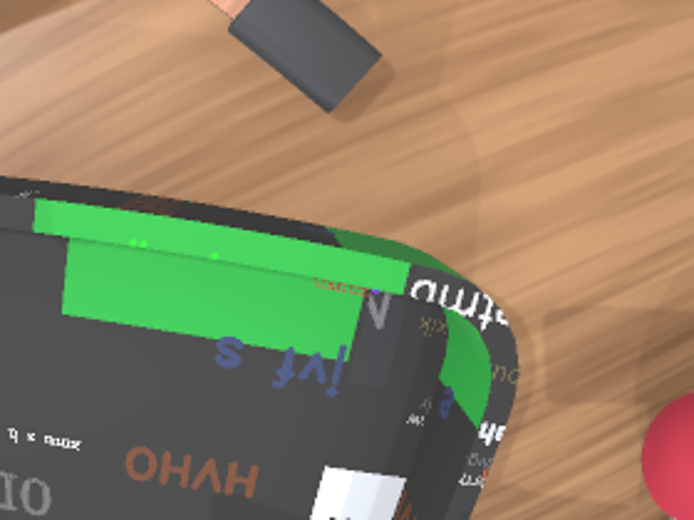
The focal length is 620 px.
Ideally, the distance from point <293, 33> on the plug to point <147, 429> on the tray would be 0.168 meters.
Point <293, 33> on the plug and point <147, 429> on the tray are 0.11 meters apart.
